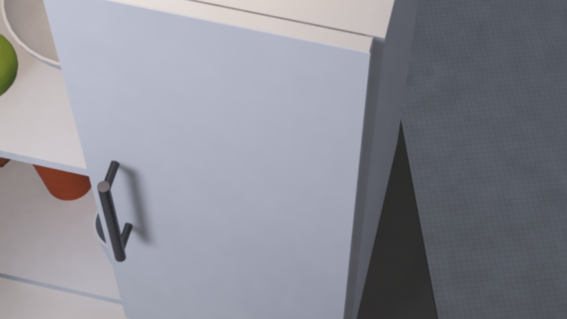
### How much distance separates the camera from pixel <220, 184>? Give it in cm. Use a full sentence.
The distance between the lens and pixel <220, 184> is 111.4 centimetres.

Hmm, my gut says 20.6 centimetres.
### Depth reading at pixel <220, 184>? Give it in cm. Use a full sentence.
The z-distance from the camera to pixel <220, 184> is 111.4 centimetres.

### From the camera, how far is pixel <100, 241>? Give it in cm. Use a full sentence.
Seen from the camera, pixel <100, 241> lies at a depth of 137.1 centimetres.

